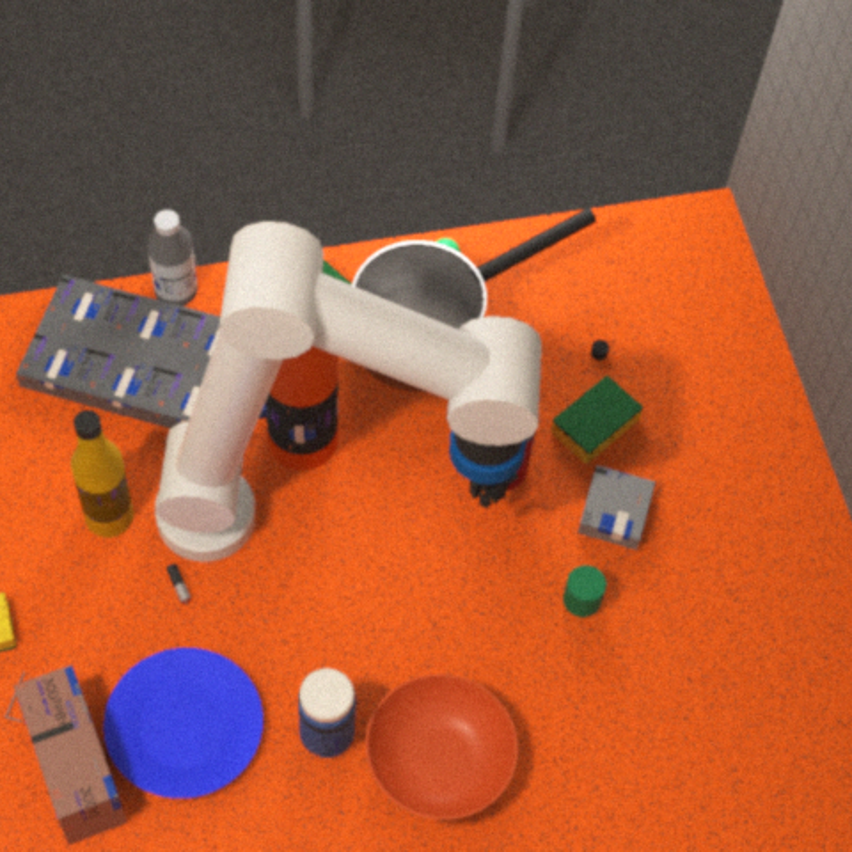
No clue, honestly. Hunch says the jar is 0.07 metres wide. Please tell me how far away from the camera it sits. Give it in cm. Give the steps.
Physical size: about 6.0 cm
Endpoints: (299, 713), (354, 713)
Size in the image = 354 - 299 = 55 px
Focal length: about 1780 px
Distance = focal length * physical size / size in the image = 1780 * 6.0 / 55 = 194.2 cm
